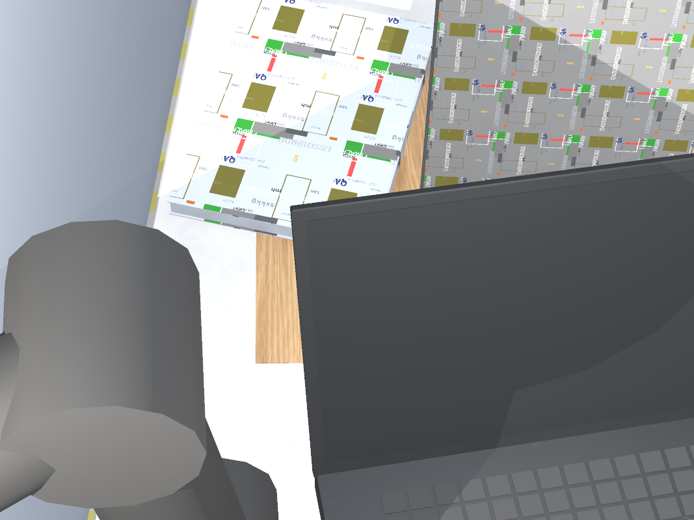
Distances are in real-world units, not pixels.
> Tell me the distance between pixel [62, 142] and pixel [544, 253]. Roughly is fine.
~84cm.
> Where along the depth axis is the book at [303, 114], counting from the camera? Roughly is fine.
~136cm.
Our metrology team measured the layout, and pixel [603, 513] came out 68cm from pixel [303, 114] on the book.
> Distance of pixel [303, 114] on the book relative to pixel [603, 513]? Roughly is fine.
68cm.
